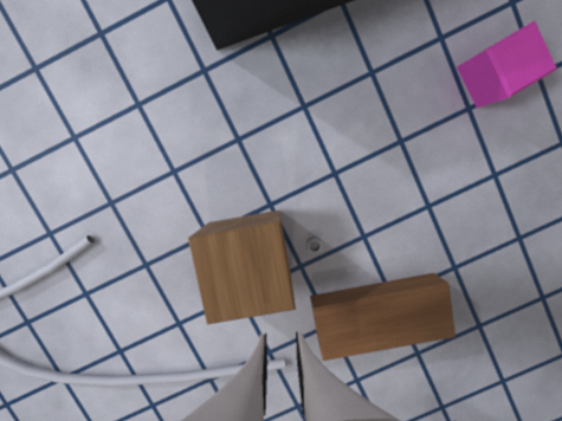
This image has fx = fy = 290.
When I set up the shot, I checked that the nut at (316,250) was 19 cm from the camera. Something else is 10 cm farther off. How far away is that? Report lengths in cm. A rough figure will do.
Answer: 29
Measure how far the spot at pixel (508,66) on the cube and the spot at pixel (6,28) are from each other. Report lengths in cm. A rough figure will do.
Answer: 29
